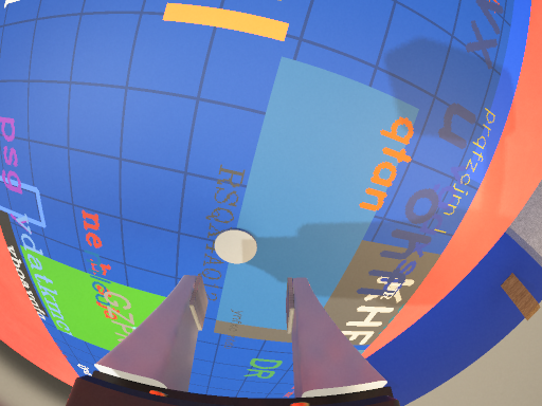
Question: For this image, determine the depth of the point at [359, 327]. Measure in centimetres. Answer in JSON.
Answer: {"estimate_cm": 16.8}

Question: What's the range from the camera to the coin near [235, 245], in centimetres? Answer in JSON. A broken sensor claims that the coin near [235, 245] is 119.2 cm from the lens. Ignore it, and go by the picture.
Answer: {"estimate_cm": 12.5}

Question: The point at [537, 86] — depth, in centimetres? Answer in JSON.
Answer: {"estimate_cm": 8.6}

